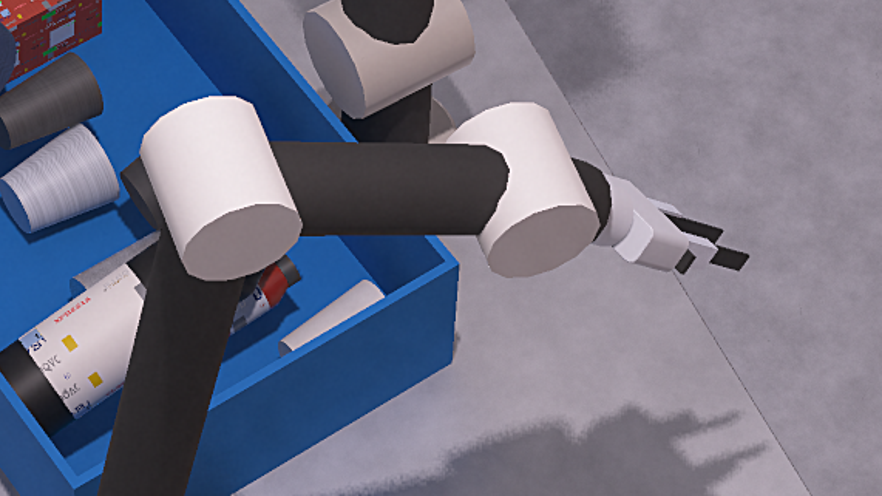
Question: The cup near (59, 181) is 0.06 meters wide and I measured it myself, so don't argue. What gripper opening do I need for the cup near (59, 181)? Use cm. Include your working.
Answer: Actual span = 6.0 cm (your figure)
No estimate is needed, so the answer is 6.0 cm.
